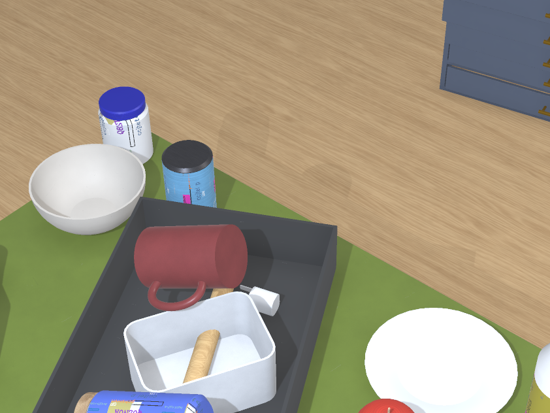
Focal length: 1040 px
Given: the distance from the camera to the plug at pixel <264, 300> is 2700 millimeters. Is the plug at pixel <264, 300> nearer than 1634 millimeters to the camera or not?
no
